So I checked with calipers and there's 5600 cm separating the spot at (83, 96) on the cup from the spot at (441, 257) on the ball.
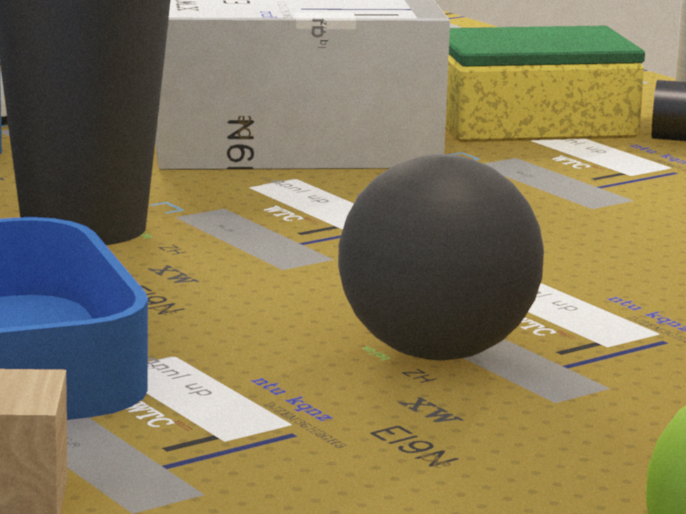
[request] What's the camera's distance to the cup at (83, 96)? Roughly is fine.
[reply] 77 cm.
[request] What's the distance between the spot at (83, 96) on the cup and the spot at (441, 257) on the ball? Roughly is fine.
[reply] That 5600 cm doesn't fit this picture. I'd estimate 18 cm.
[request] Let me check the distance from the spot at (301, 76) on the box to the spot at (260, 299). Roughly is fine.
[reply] 17 cm.
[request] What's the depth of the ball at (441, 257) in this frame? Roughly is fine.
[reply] 66 cm.
